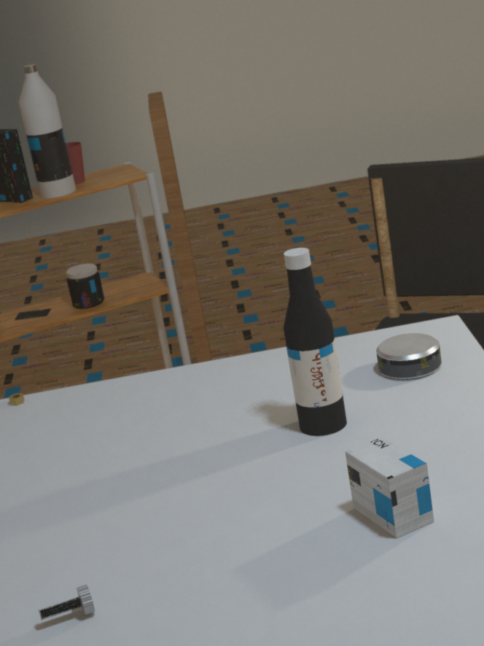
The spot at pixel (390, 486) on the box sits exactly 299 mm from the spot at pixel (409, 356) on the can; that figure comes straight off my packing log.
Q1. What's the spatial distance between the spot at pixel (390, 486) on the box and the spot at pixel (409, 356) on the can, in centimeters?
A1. From what you told me, 29.9 cm.

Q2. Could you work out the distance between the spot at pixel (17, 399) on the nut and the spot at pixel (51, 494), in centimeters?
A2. 23.3 cm

